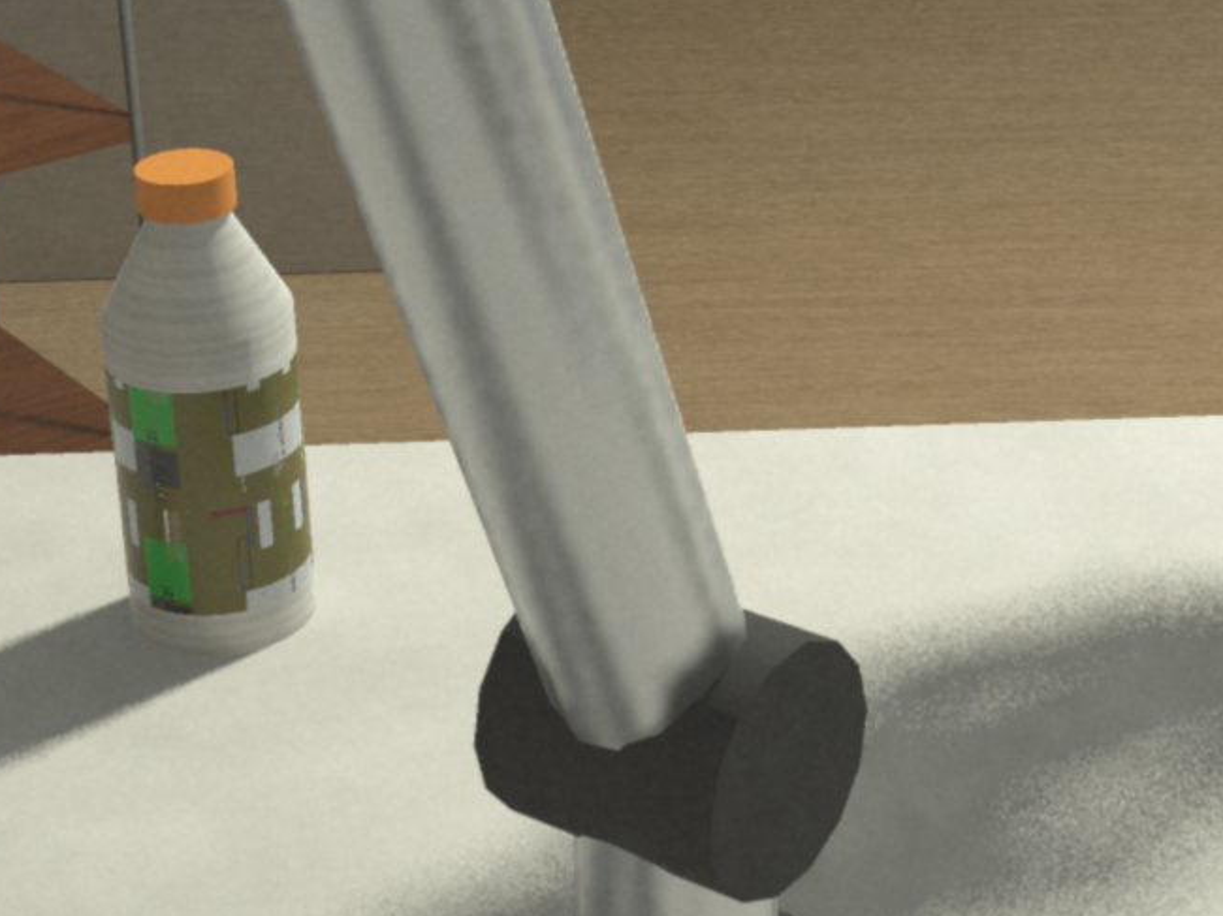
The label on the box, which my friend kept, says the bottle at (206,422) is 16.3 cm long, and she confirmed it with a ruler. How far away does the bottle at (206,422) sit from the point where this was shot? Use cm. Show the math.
True size = 16.3 cm (your figure)
Edges: (181, 149), (227, 653)
Size in pixels = sqrt((227 - 181)**2 + (653 - 149)**2) = 506 px
Focal length ~ 3130 px
Depth = focal length * true size / size in pixels = 3130 * 16.3 / 506 = 100.8 cm
